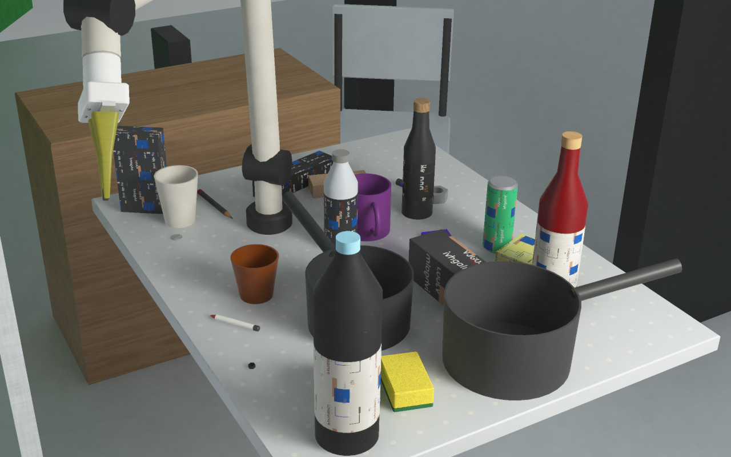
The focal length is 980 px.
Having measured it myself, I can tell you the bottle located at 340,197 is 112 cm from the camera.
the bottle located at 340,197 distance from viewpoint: 112 cm.
